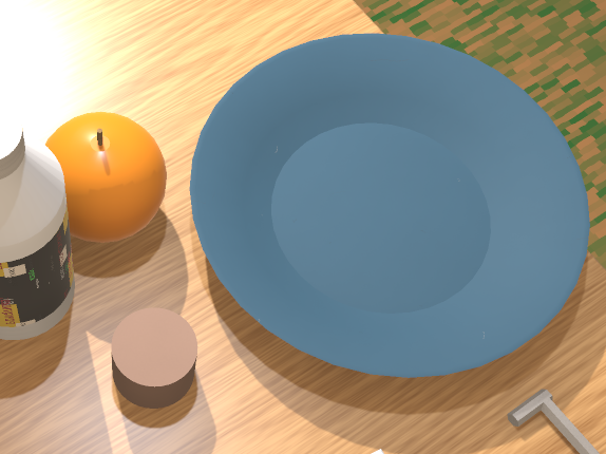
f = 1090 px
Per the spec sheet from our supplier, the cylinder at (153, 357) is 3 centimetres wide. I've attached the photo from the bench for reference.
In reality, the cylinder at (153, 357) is 3 centimetres wide.
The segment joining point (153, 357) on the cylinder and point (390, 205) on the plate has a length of 12 centimetres.
